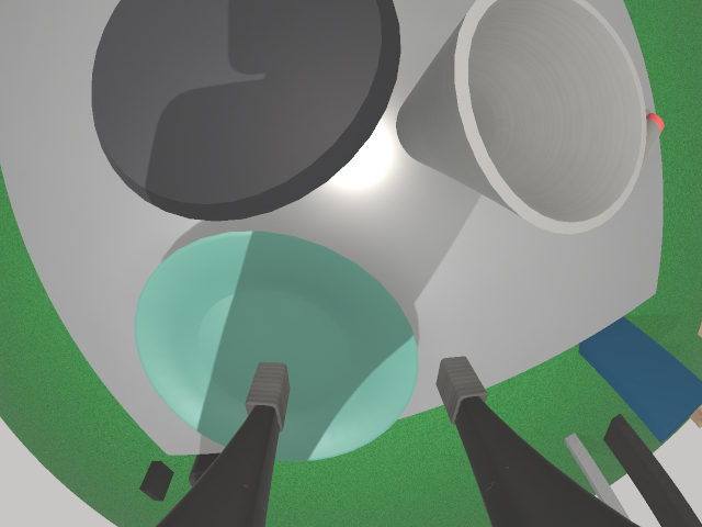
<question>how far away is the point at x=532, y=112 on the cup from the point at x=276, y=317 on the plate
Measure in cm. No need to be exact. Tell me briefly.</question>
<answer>Roughly 18 centimetres.</answer>
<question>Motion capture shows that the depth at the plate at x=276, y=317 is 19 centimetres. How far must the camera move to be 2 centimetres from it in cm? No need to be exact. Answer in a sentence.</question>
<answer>Going by the figure you gave, it's 17 centimetres.</answer>
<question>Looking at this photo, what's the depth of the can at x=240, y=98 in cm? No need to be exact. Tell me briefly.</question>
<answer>Depth: 4 centimetres.</answer>
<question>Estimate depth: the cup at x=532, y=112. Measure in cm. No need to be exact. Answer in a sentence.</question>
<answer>The camera is 10 centimetres from the cup at x=532, y=112.</answer>
